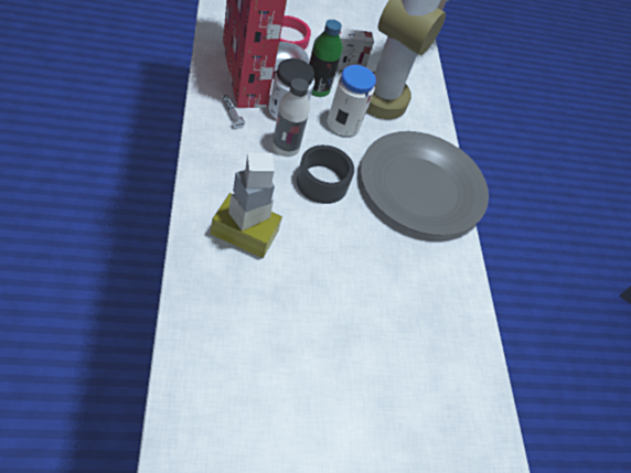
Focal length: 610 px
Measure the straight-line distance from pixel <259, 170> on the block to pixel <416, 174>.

397 millimetres.

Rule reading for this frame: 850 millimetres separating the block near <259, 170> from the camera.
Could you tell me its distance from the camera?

850 millimetres.

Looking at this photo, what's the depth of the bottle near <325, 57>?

1138 millimetres.

